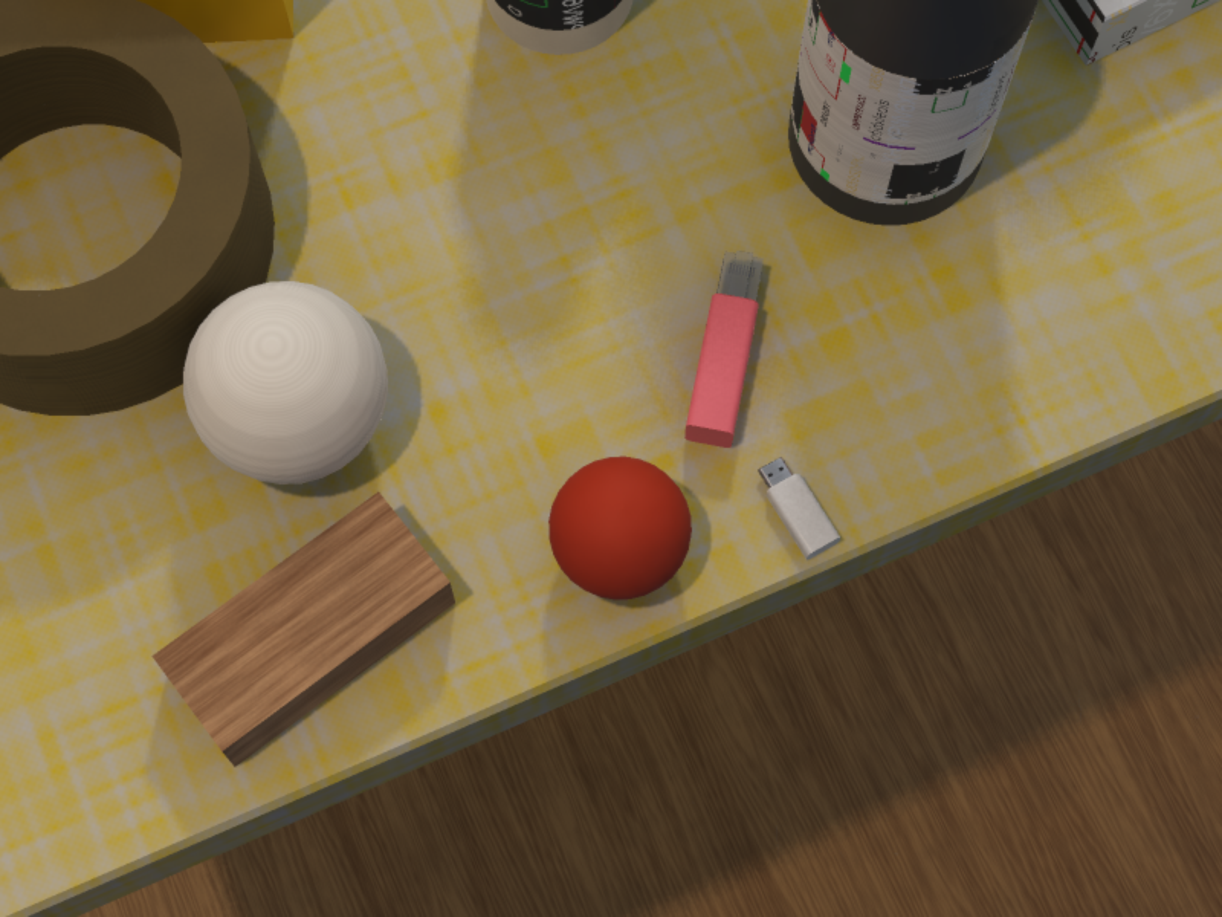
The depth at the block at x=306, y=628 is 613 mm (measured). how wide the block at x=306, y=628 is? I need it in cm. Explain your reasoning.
Depth = 61.3 cm (as stated)
Opposite edges: (266, 573), (347, 682)
Apparent size = sqrt((347 - 266)^2 + (682 - 573)^2) = 136 px
Focal length: about 2220 px
Real size = depth * apparent size / focal length = 61.3 * 136 / 2220 = 3.8 cm
